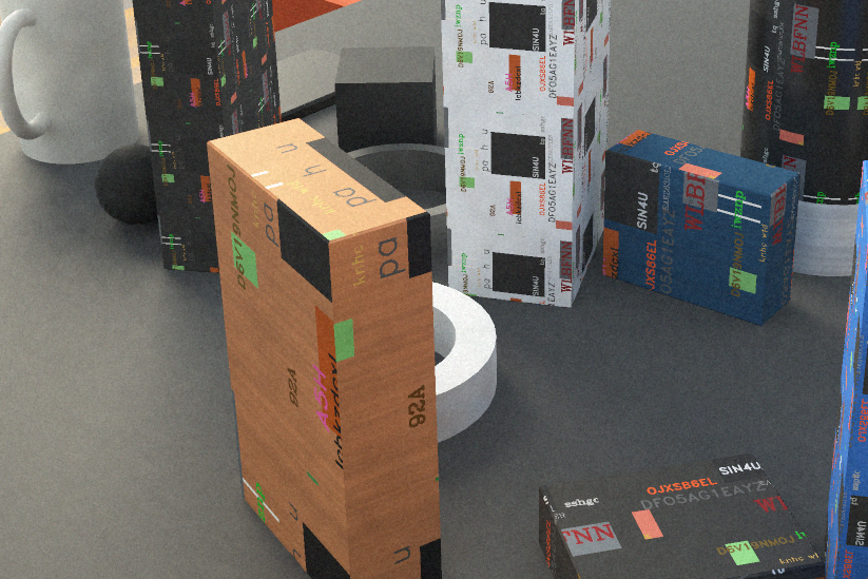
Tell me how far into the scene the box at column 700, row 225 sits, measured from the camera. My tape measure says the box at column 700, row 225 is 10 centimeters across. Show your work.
Actual size ~ 10.0 cm, as given
Edges: (605, 202), (793, 252)
Size in pixels = sqrt((793 - 605)**2 + (252 - 202)**2) = 195 px
Focal length ~ 1610 px
Depth = focal length * actual size / size in pixels = 1610 * 10.0 / 195 = 82.6 cm
